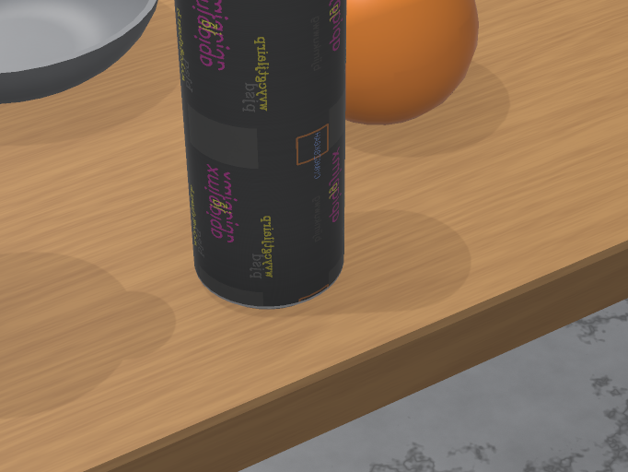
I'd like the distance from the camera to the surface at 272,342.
The surface at 272,342 sits about 48.5 cm away.

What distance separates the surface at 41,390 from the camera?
It's roughly 46.8 cm from the lens.

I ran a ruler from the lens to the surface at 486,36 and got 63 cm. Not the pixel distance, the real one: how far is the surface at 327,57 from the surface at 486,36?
20.9 cm

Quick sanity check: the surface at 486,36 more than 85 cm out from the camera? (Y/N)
N

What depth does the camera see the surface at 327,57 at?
That's 43.7 cm.

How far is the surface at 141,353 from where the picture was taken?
The depth is 47.8 cm.

